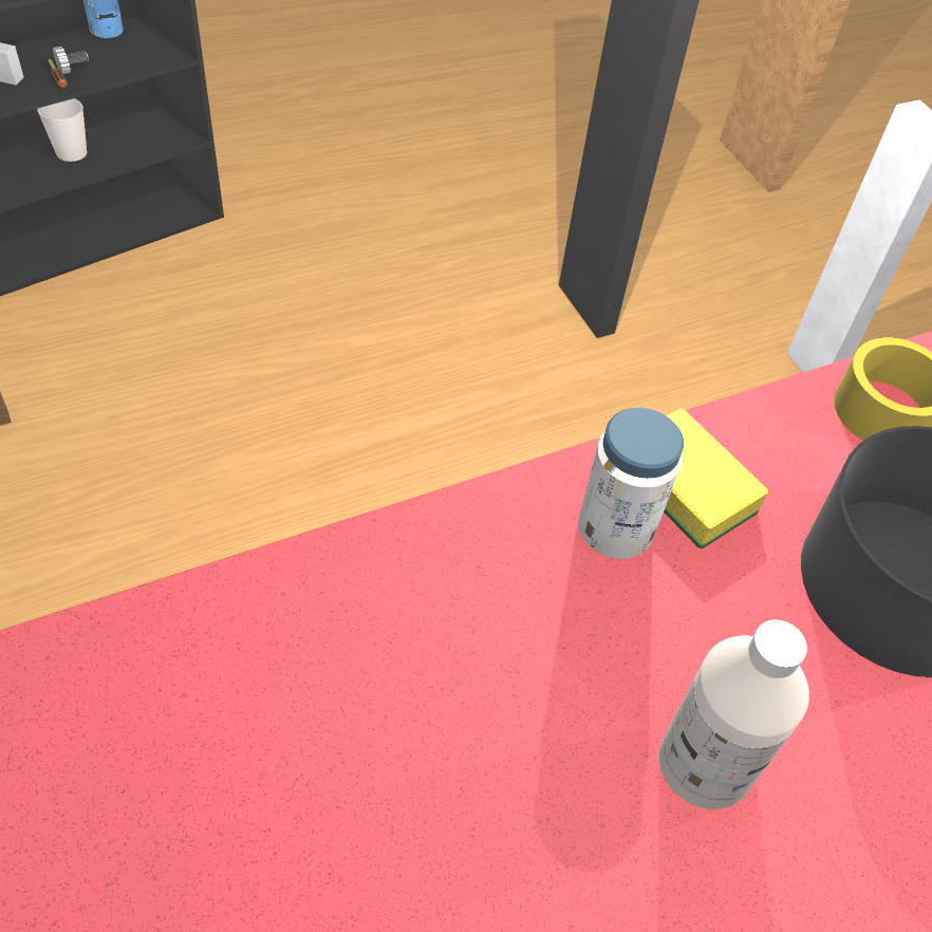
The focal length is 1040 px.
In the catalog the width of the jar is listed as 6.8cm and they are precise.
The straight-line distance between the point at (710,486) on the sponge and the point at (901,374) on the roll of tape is 30.3cm.
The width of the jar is 6.8cm.
